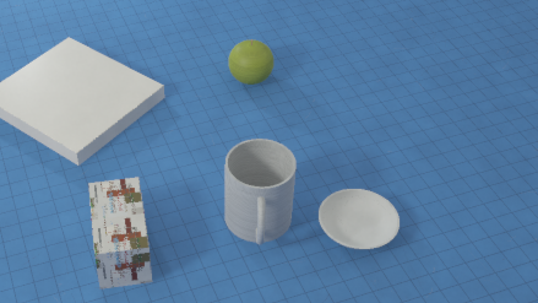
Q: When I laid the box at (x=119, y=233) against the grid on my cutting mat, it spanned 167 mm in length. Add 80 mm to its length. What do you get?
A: 247 mm.
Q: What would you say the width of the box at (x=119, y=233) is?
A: Approx. 79 mm.
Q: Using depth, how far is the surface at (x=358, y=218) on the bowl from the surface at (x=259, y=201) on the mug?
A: Approx. 206 mm.
